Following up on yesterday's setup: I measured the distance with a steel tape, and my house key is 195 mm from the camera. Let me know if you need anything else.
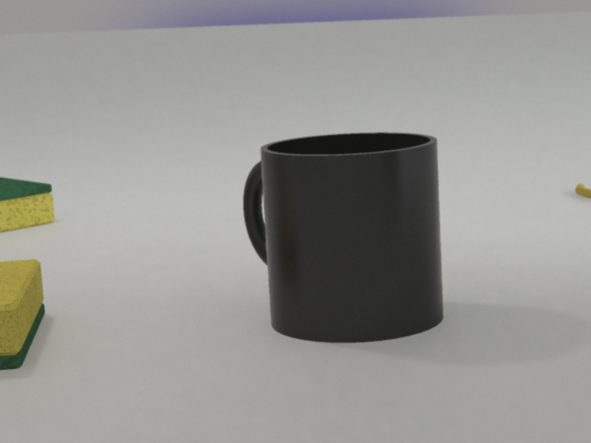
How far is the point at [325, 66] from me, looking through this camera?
about 2502 mm
